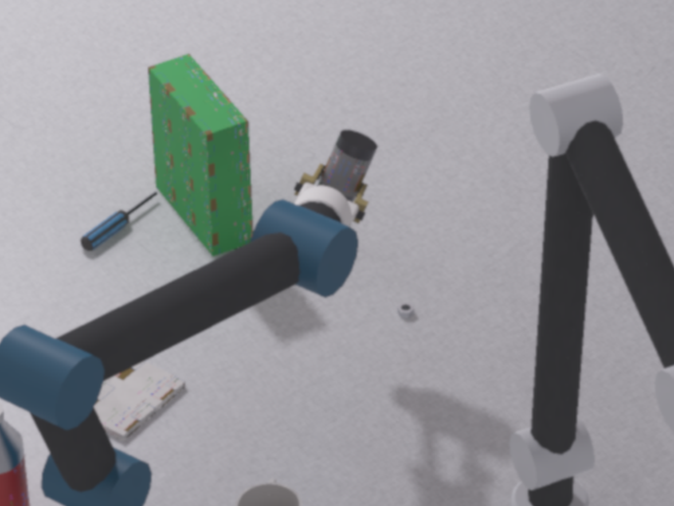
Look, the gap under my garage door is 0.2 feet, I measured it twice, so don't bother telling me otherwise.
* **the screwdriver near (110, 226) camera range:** 14.3 feet
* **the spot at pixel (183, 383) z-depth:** 13.5 feet
